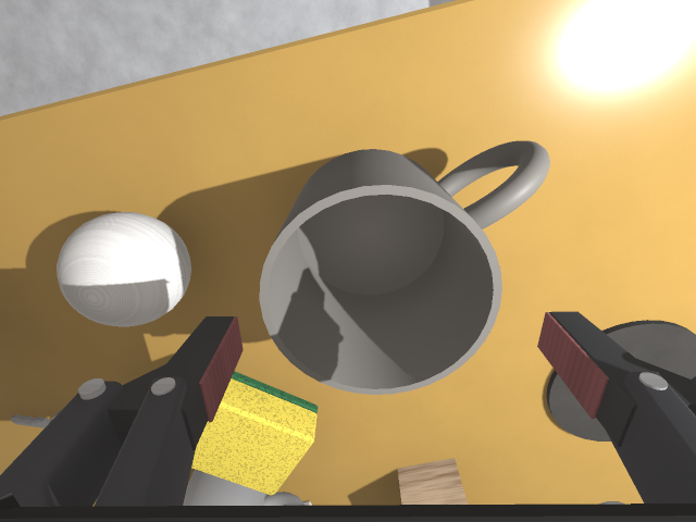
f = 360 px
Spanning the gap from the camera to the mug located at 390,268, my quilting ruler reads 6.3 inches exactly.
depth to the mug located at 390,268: 6.3 inches
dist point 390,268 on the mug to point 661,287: 4.9 inches
